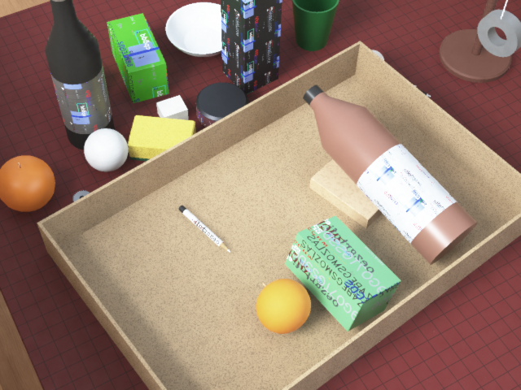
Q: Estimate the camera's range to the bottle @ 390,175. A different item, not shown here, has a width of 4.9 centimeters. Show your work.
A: Actual size ≈ 8.6 cm
Opposite edges: (360, 189), (403, 147)
Size in pixels = sqrt((403 - 360)^2 + (189 - 147)^2) = 60 px
Focal length ≈ 820 px
Depth = focal length * actual size / size in pixels = 820 * 8.6 / 60 = 117.5 cm
